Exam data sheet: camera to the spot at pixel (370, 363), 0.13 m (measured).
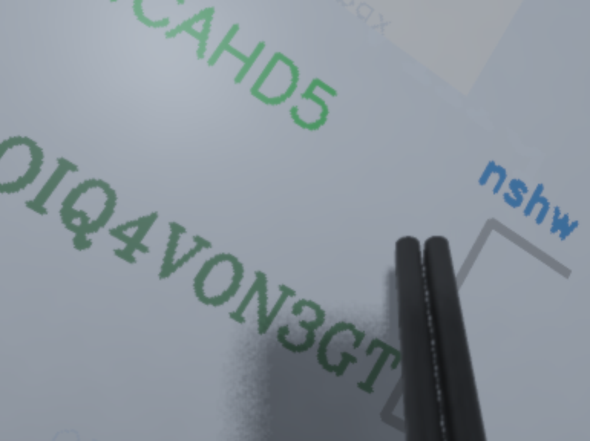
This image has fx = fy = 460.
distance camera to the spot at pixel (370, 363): 0.13 m
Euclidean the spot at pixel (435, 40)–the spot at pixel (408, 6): 0.013 m
